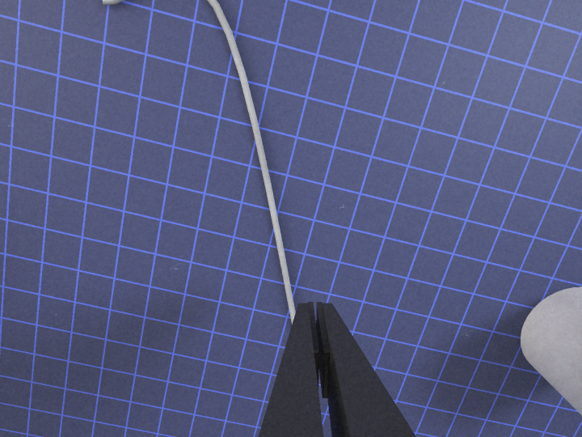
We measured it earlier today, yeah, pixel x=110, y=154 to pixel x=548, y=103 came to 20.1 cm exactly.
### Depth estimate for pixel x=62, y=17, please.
About 15.5 cm.

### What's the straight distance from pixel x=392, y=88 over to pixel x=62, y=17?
About 14.5 cm.

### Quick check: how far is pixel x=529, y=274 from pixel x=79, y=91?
About 23.3 cm.

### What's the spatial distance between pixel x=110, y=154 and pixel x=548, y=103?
20.1 cm.

